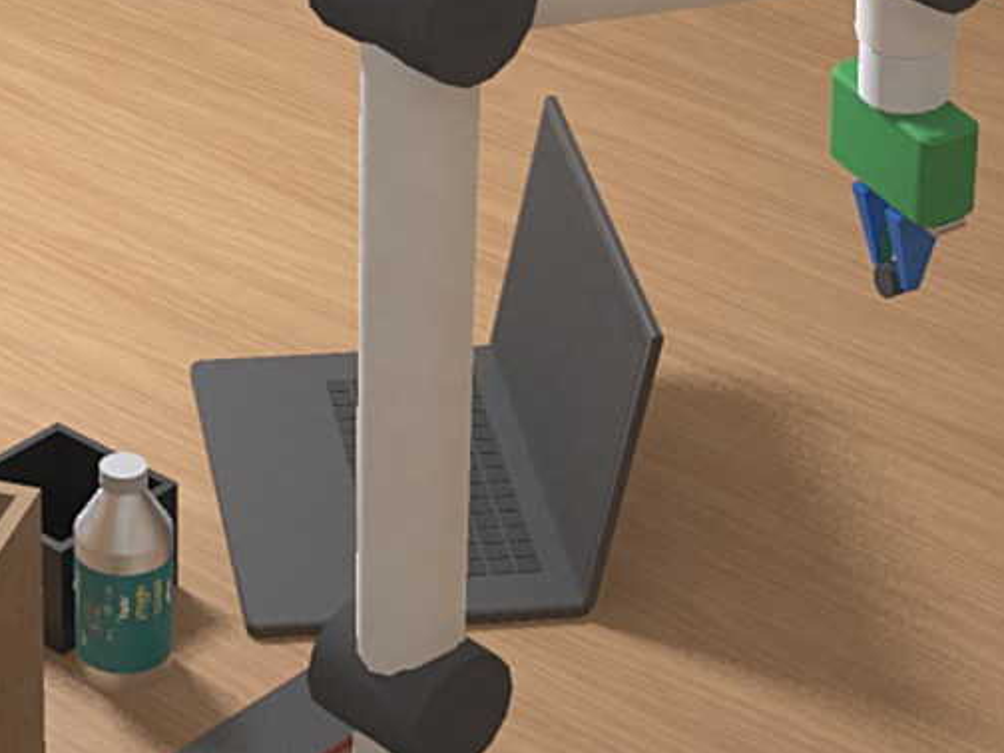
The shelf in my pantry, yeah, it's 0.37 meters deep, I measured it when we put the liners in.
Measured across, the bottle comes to 0.06 meters.
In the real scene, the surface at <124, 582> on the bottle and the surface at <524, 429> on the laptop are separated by 0.42 meters, point to point.
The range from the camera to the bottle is 2.21 meters.
